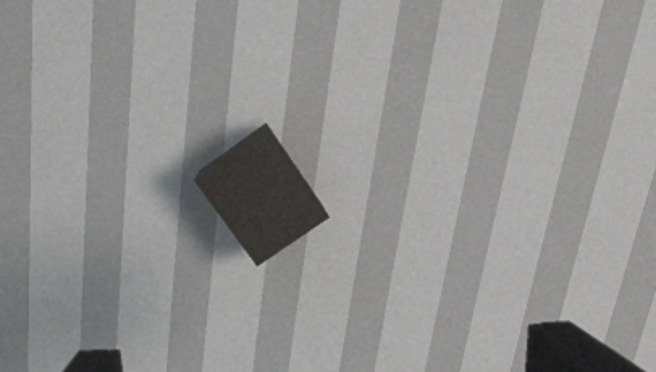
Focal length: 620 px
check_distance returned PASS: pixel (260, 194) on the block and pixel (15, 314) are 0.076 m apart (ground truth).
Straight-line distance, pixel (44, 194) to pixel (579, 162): 0.136 m.
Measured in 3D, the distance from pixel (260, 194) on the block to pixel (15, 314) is 0.076 m.
